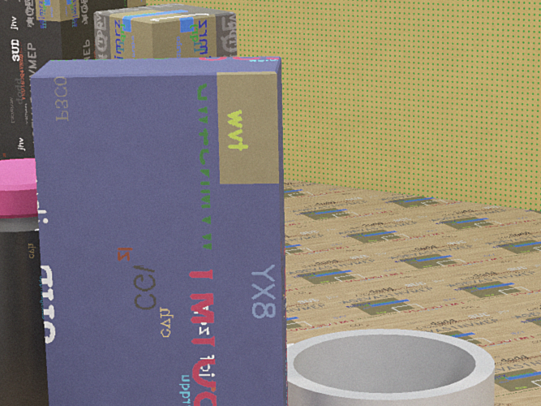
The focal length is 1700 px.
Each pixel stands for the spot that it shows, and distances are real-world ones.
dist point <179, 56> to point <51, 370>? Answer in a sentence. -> The vector from point <179, 56> to point <51, 370> has a length of 13.3 centimetres.
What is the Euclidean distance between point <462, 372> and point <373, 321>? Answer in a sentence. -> As the crow flies, point <462, 372> to point <373, 321> is 268.1 centimetres.
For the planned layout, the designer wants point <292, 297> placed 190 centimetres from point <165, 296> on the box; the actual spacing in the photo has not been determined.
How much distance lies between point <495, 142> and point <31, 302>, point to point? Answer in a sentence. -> The segment joining point <495, 142> and point <31, 302> has a length of 361.6 centimetres.
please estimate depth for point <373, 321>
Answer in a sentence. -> In camera coordinates, point <373, 321> has a depth of 340.2 centimetres.
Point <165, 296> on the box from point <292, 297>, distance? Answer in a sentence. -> Taking depth into account, point <165, 296> on the box and point <292, 297> are 295.2 centimetres apart.
